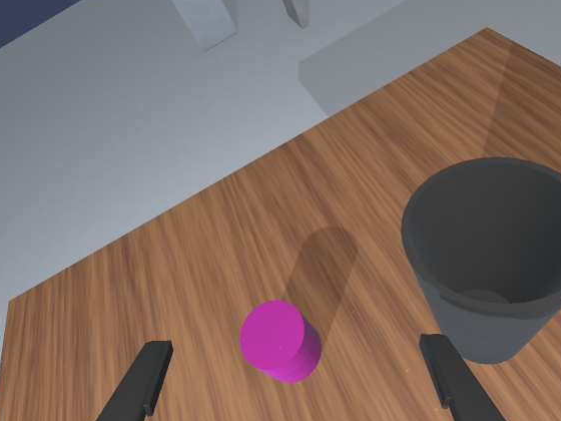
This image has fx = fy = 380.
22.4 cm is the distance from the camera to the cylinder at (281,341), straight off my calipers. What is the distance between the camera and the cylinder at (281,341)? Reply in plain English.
It's 22.4 cm, as stated.
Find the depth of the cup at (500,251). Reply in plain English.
The camera is 19.3 cm from the cup at (500,251).
